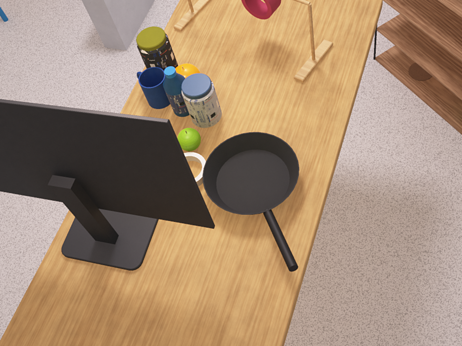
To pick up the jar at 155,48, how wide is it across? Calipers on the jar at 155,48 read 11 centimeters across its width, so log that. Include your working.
Physical size ≈ 11.0 cm (as stated)
There's nothing to calculate: the width is 11.0 cm.
